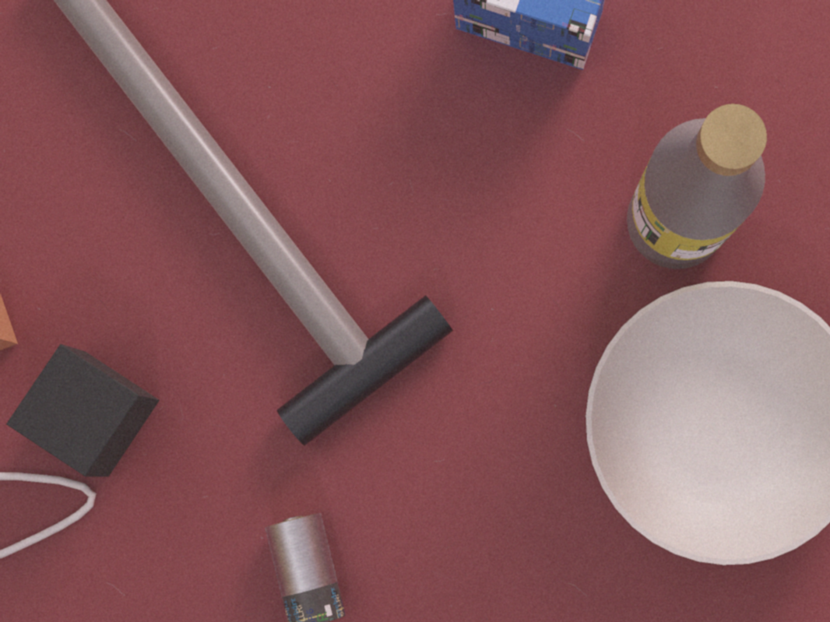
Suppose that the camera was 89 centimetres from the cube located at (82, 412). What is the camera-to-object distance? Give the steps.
Distance = 89.0 cm, as given
There's nothing to calculate: the depth is 89.0 cm.
